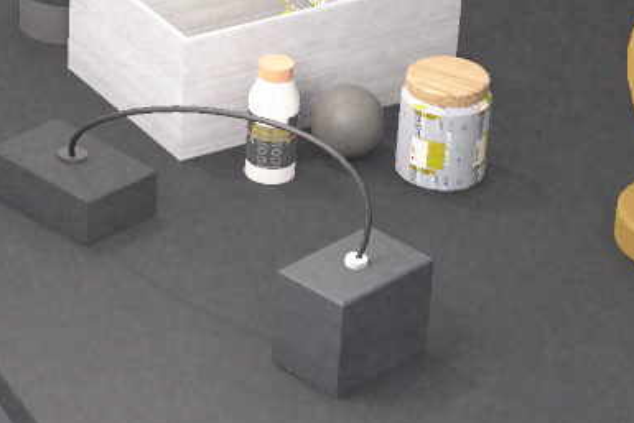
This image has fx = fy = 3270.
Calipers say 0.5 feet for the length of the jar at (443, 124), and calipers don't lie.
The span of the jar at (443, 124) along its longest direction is 0.5 feet.
